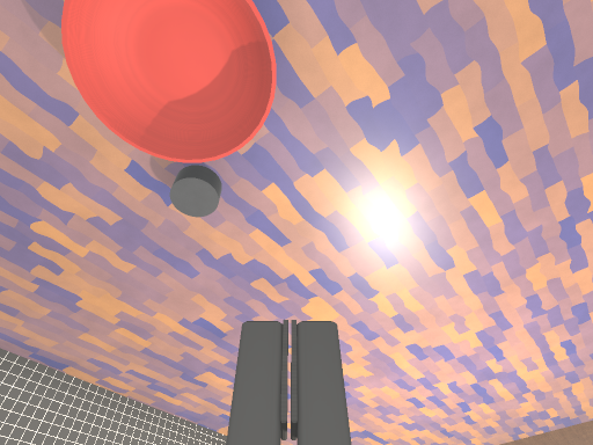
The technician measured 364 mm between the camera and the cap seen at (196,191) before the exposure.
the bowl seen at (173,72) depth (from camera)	309 mm
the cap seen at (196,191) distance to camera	364 mm
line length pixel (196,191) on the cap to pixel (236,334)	311 mm
